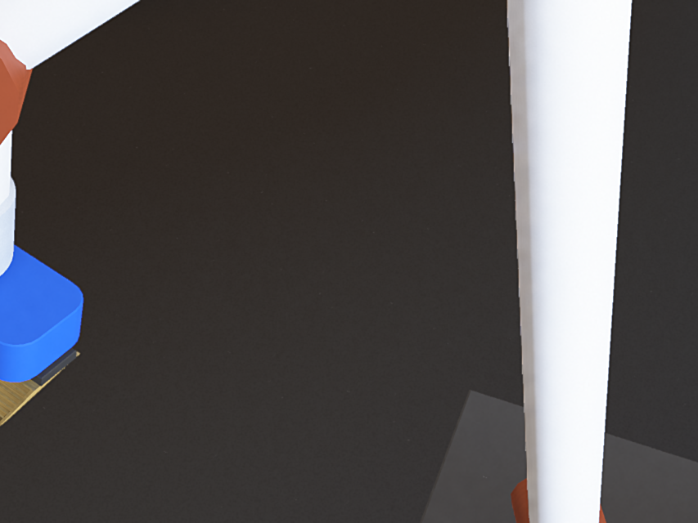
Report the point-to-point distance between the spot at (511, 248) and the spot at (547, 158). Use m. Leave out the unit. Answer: 1.803
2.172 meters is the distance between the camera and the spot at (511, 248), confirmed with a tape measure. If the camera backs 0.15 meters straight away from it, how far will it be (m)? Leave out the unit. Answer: 2.322
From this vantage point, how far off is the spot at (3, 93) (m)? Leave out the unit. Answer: 0.334
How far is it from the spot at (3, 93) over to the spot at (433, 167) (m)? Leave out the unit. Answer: 2.082
